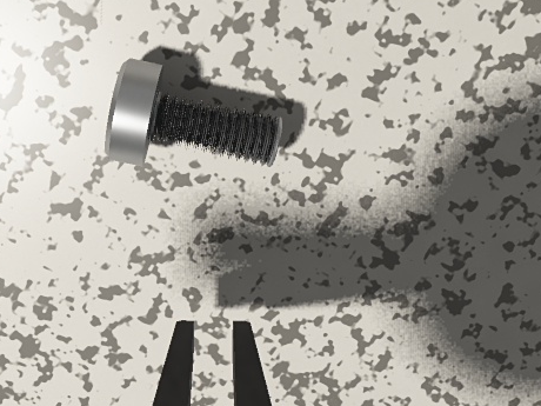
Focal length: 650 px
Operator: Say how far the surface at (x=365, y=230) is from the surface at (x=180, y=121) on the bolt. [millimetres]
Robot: 48
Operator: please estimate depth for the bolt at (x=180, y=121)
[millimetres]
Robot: 116
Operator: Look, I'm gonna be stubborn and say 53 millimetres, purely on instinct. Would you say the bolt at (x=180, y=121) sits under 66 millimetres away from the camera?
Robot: No
